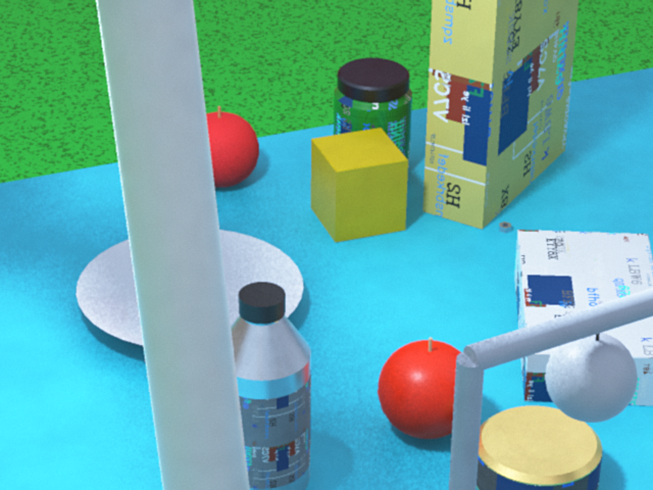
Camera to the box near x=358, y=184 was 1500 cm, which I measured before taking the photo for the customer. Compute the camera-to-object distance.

1500 cm can't be right. It looks like about 1471 mm.

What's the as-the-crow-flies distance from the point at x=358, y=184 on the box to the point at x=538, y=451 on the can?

It's about 349 mm.

